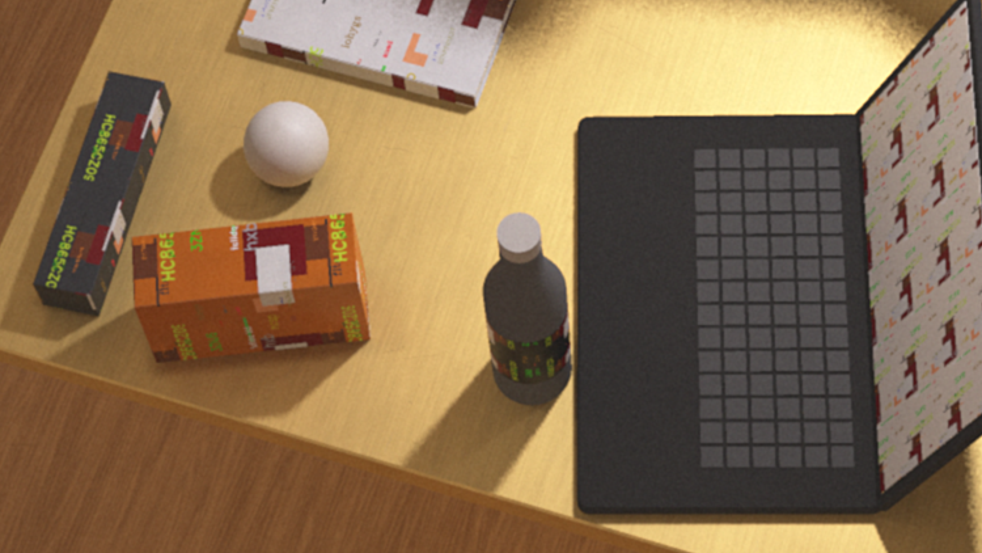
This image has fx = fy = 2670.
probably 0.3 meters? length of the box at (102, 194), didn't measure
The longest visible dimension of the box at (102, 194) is 0.2 meters.
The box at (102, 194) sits 2.06 meters from the camera.
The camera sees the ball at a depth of 2.04 meters.
